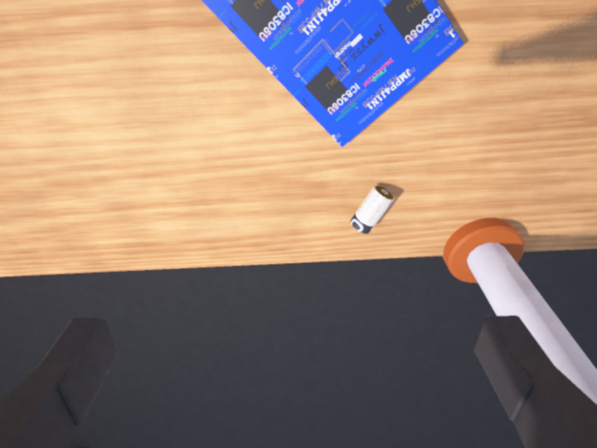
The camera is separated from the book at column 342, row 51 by 315 millimetres.
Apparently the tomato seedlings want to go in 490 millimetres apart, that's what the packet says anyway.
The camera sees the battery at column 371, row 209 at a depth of 395 millimetres.
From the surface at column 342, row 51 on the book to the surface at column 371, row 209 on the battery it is 160 millimetres.
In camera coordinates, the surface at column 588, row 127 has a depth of 372 millimetres.
